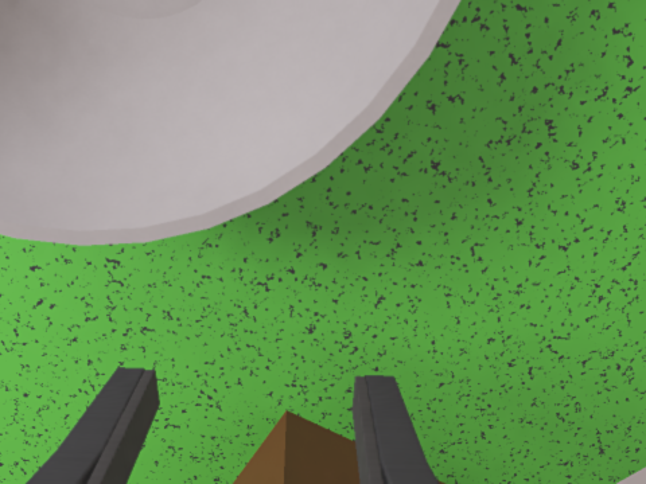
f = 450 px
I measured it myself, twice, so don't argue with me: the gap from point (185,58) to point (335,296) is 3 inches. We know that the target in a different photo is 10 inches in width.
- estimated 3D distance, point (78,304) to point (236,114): 3 inches
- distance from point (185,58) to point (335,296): 3 inches
